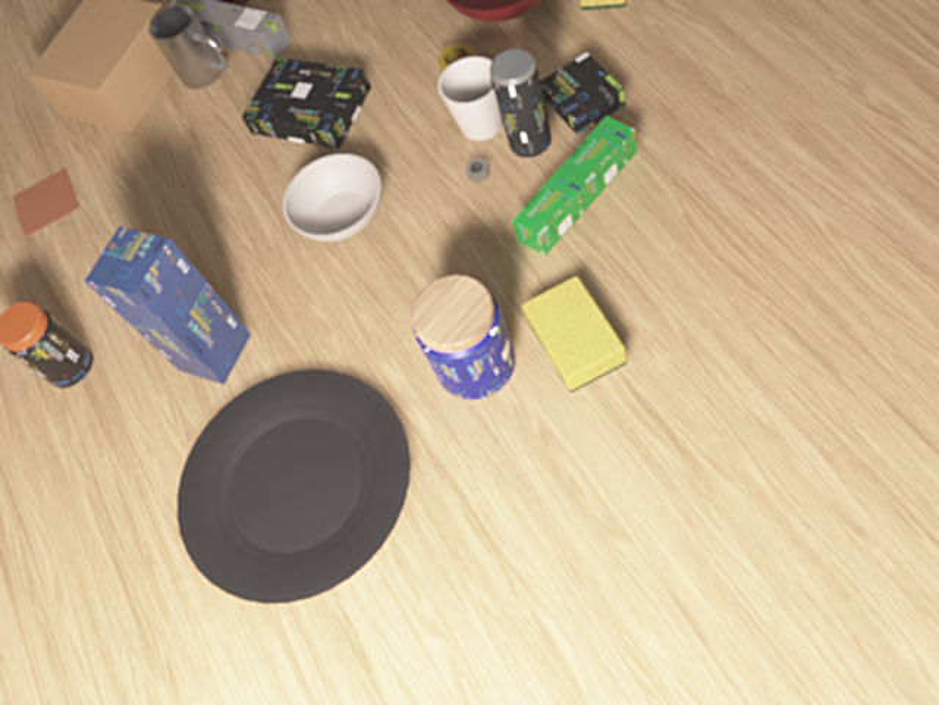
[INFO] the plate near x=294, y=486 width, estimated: 26 centimeters
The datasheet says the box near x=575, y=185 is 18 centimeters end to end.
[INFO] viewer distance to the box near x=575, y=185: 107 centimeters
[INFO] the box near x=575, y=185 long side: 18 centimeters
